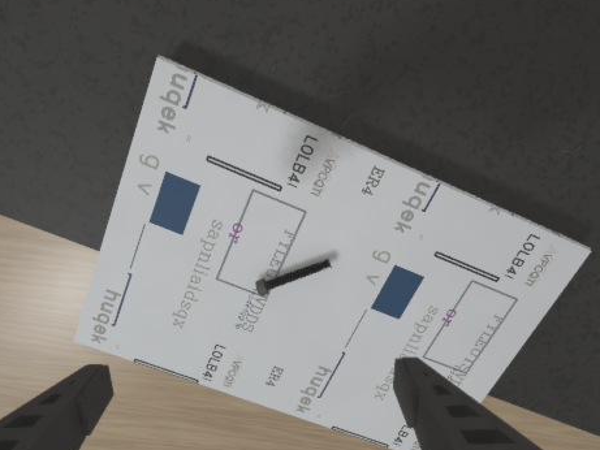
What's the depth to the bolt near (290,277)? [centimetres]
18 centimeters
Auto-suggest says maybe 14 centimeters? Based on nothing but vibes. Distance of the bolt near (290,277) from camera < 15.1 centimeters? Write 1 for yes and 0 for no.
0
